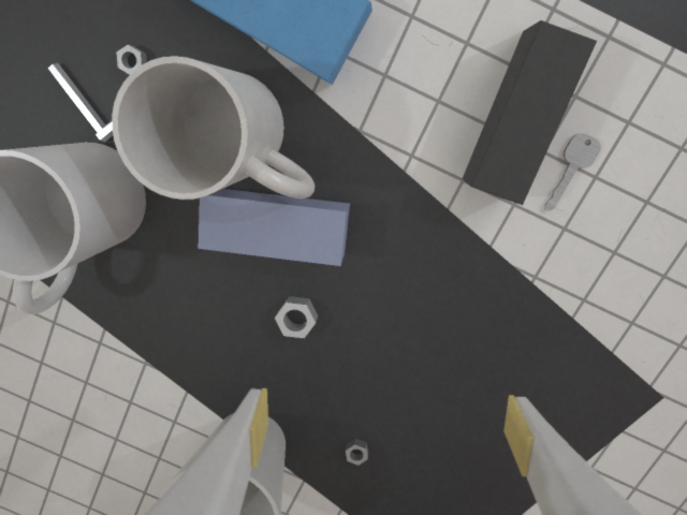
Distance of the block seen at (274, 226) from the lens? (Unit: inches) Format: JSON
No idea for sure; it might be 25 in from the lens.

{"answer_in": 13.2}

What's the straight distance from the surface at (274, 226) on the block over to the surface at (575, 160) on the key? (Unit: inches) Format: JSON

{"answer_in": 7.9}

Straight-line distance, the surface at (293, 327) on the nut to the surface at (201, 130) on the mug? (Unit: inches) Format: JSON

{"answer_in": 6}

